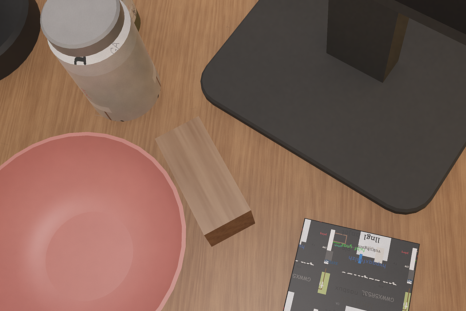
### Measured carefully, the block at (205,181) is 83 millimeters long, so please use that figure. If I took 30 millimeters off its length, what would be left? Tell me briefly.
That comes to 53 millimeters.

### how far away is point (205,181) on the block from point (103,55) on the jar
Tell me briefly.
Straight line: 103 millimeters.

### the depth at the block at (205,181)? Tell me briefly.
Depth: 394 millimeters.

